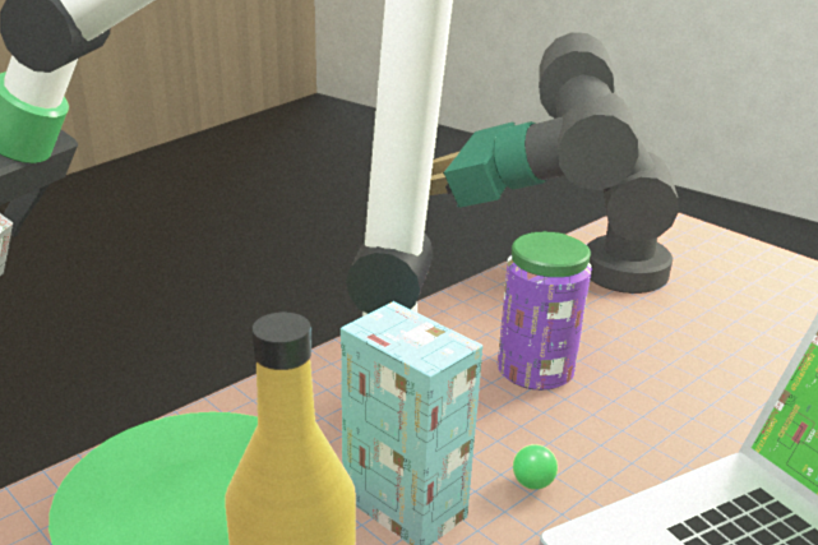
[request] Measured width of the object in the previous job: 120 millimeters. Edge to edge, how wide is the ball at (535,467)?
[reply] 38 millimeters or so.
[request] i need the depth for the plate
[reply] I'd estimate 769 millimeters.
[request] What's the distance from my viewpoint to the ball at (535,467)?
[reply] Depth: 775 millimeters.
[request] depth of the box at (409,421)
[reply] About 676 millimeters.
